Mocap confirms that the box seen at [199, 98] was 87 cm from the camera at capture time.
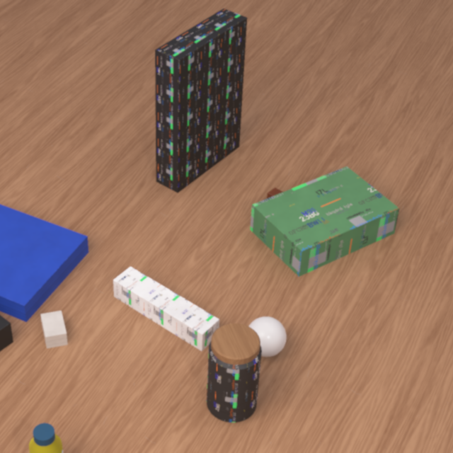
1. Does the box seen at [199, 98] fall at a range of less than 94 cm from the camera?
Yes.
